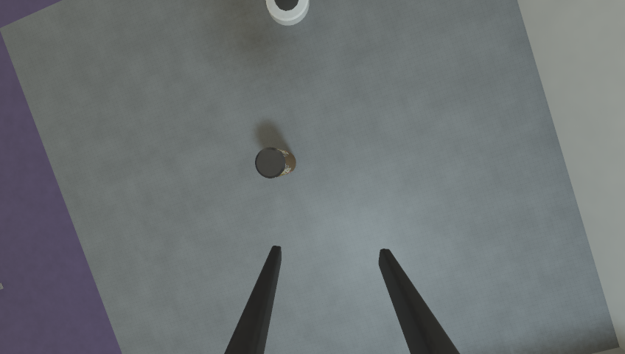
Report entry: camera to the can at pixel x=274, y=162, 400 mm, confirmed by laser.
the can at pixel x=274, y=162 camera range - 400 mm.
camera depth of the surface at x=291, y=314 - 555 mm.
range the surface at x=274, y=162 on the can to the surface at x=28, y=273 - 2029 mm.
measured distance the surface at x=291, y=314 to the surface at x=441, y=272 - 353 mm.
